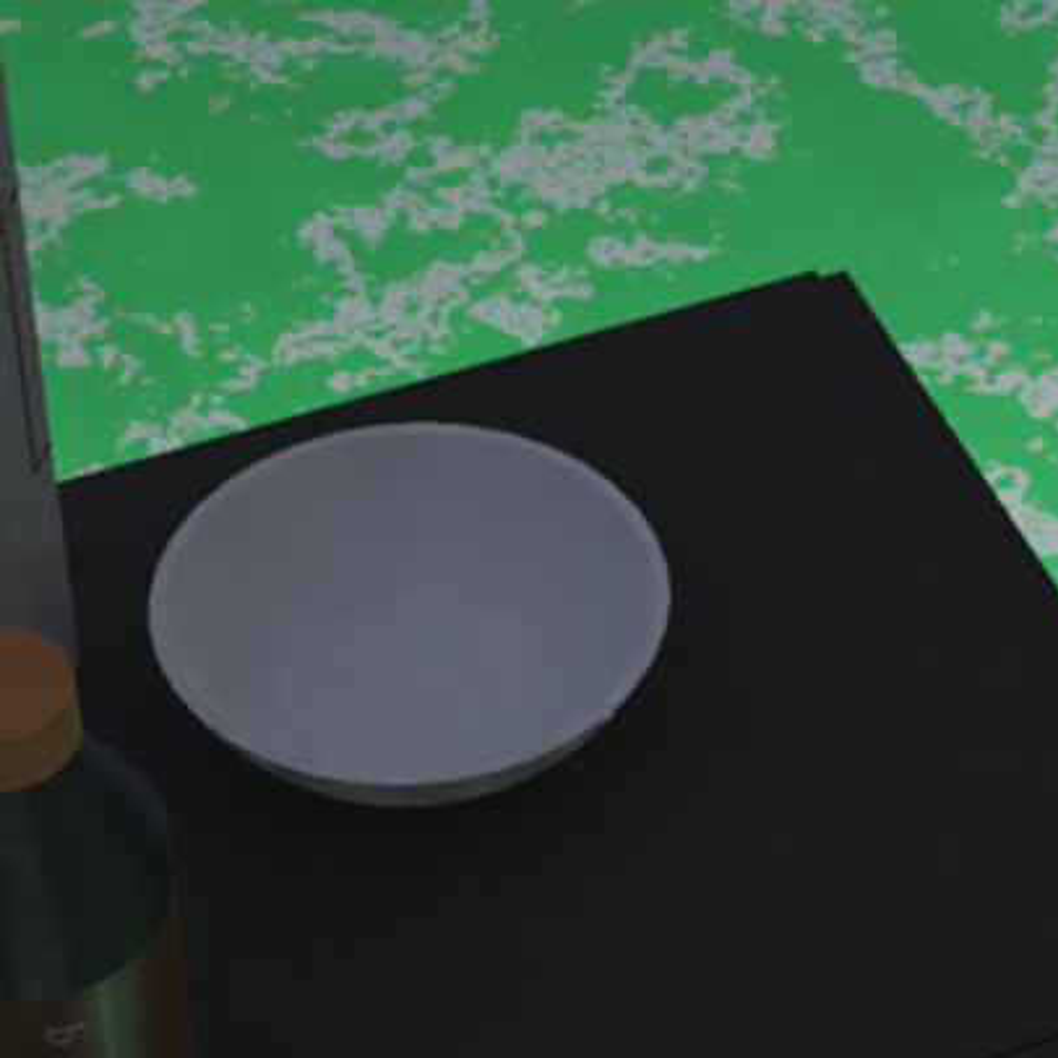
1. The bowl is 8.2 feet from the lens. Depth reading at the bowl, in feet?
8.2 feet
